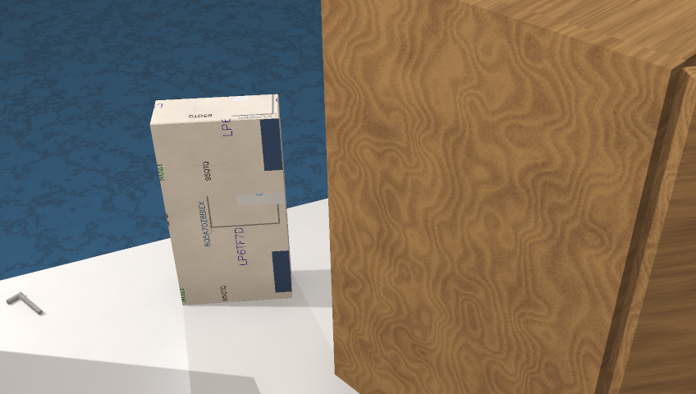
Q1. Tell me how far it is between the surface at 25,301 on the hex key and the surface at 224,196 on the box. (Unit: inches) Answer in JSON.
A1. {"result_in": 8.5}

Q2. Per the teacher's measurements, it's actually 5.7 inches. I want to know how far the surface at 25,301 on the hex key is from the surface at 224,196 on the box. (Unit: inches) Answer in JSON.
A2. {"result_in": 5.7}

